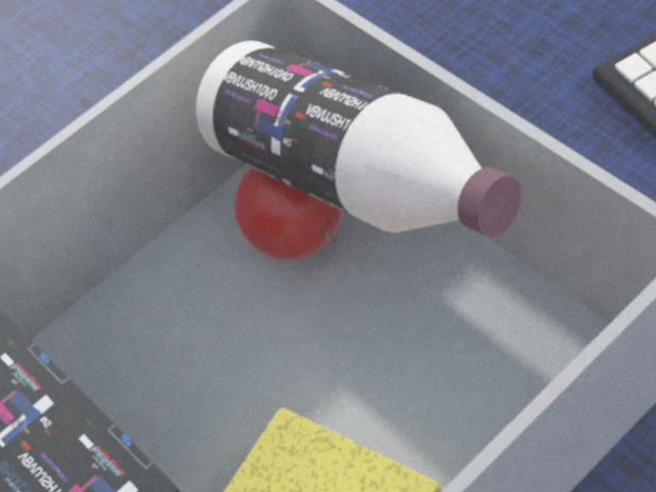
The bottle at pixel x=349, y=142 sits 59.3cm from the camera.
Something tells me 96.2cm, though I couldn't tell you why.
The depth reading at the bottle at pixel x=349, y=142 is 59.3cm.
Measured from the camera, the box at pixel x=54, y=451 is 56.5cm away.
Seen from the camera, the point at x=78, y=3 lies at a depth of 90.1cm.
